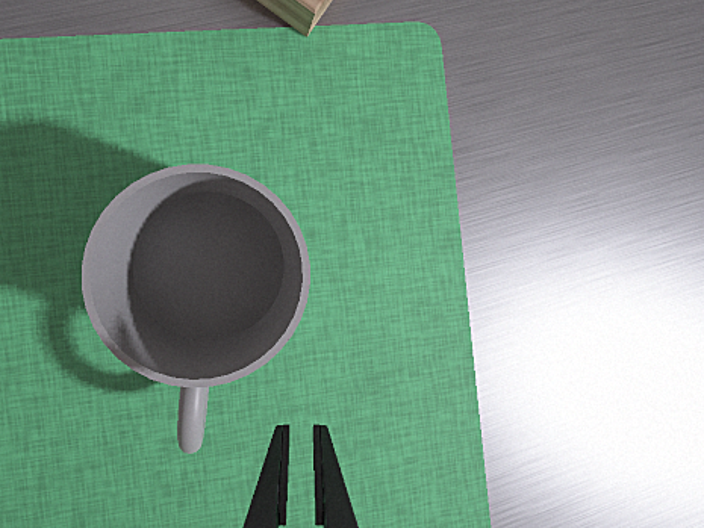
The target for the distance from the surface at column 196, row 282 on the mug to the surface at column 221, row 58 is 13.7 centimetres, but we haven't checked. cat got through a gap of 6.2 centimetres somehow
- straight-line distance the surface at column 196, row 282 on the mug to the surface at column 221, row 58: 11.9 centimetres.
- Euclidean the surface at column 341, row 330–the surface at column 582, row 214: 16.1 centimetres.
